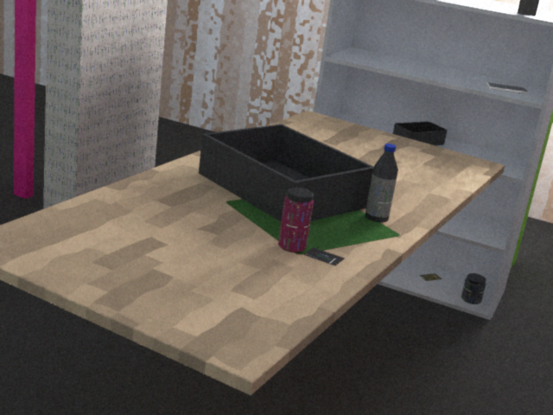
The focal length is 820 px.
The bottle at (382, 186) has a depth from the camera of 2.15 meters.
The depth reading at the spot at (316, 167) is 2.4 meters.
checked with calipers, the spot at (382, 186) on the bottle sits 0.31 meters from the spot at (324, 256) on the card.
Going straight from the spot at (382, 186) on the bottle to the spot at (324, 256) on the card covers 0.31 meters.
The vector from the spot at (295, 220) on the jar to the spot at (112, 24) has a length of 1.65 meters.
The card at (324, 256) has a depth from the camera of 1.94 meters.
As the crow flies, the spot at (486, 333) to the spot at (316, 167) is 1.19 meters.
